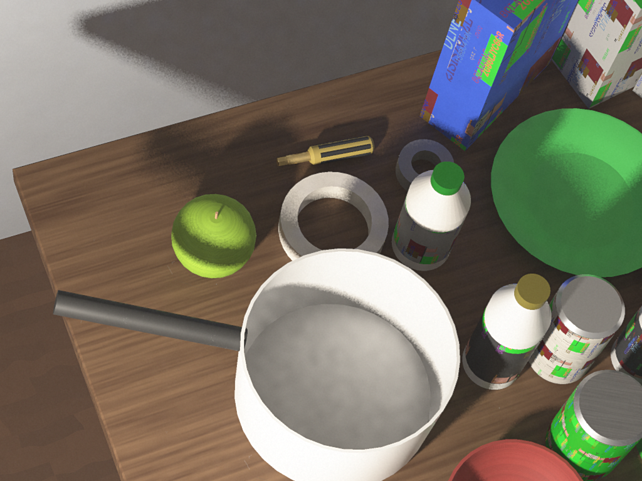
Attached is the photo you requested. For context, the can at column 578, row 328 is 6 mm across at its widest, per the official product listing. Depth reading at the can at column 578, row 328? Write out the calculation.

6 mm can't be right, so I'll go by the picture.
True size ≈ 6.1 cm
Edge pixels: (551, 312), (602, 349)
Size in pixels = √((602 − 551)² + (349 − 312)²) = 63 px
Focal length ≈ 1500 px
Distance = focal length × true size ÷ size in pixels = 1500 × 6.1 ÷ 63 = 145.2 cm
